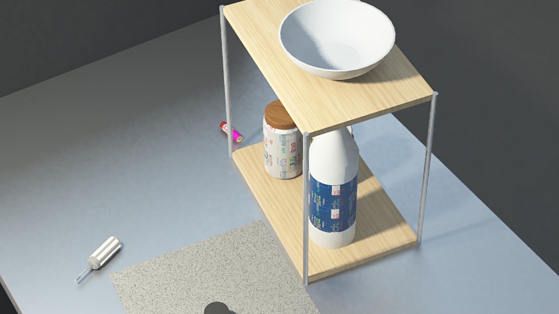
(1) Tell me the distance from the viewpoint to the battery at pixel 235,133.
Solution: 2 m, roughly.
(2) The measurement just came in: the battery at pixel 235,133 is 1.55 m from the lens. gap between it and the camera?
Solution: Depth: 1.55 m.
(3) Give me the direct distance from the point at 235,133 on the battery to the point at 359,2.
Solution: I get 0.33 m.
